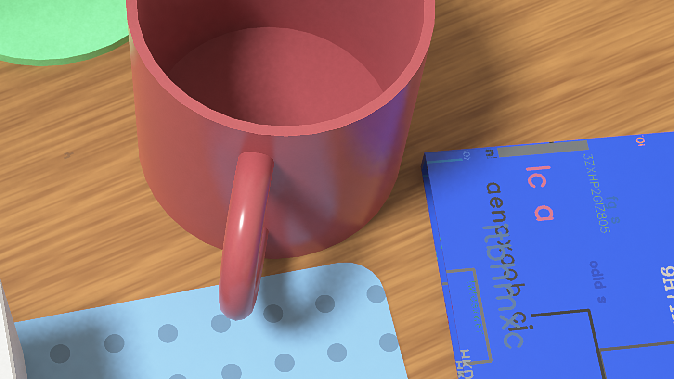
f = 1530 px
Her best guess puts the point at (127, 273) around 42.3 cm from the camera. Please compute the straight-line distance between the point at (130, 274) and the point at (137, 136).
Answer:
4.3 cm.
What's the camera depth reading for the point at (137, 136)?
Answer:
47.4 cm.
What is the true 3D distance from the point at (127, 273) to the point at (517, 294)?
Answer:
12 cm.
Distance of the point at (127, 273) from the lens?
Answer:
47.2 cm.
